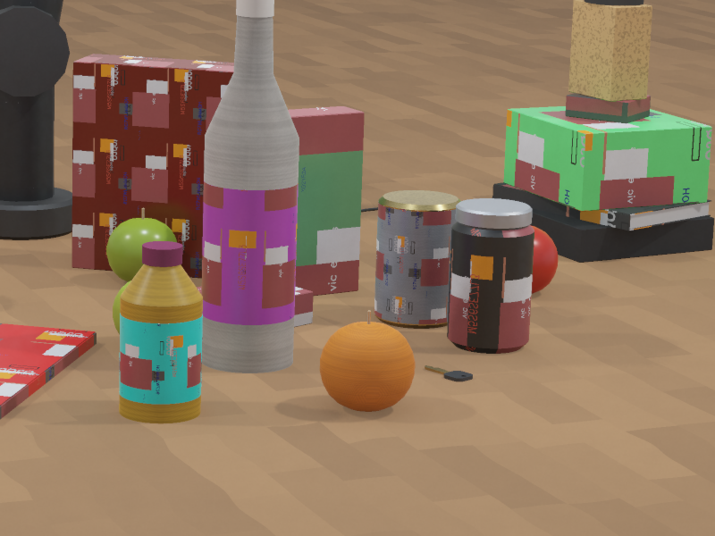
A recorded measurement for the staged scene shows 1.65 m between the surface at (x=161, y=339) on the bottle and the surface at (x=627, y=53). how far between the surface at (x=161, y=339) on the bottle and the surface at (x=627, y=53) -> It comes to 1.65 m.
